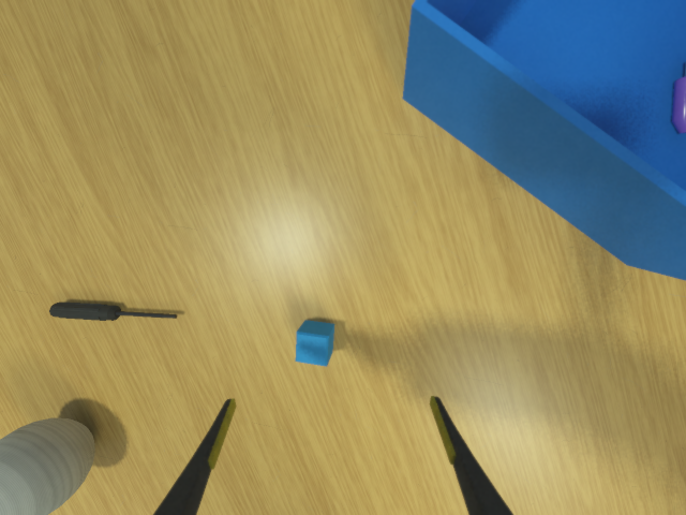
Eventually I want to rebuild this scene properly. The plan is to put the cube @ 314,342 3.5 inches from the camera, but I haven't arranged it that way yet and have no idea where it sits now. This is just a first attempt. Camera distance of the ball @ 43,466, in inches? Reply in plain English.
7.6 inches.
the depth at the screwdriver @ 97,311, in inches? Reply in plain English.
About 8 inches from the camera.
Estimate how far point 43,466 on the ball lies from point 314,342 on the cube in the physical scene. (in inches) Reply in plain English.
About 8.2 inches.
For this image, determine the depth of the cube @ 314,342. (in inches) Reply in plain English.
I'd estimate 6.7 inches.
